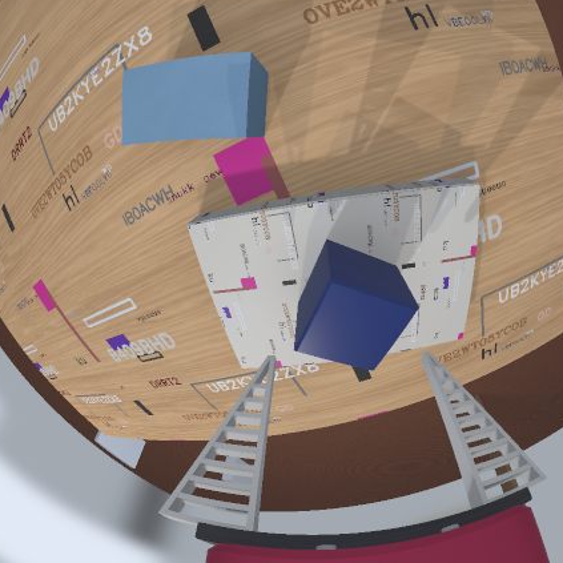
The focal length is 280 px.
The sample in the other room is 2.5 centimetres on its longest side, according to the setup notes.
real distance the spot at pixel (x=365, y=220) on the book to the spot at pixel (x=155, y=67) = 13.8 centimetres
